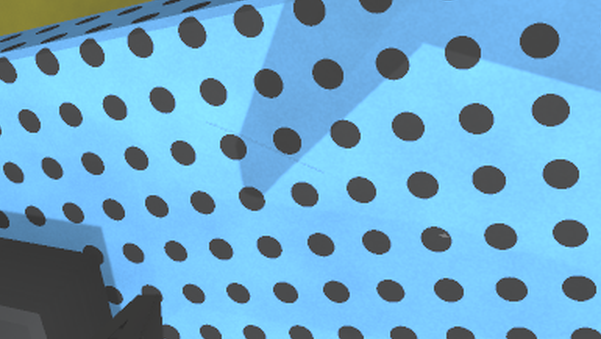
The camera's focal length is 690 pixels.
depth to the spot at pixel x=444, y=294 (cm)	16.7
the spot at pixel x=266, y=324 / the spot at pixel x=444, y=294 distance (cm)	5.3
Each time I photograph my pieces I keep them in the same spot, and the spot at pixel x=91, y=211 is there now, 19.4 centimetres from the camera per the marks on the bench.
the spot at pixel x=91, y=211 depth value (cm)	19.4
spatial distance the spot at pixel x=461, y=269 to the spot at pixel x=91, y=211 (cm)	10.1
